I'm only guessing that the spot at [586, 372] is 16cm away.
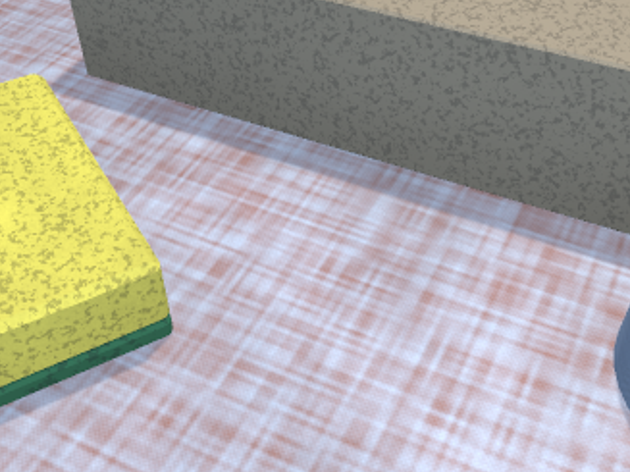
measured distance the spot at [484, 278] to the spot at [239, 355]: 7.1cm
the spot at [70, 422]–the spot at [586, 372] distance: 12.6cm
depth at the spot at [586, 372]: 20cm
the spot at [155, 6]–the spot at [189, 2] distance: 1.4cm
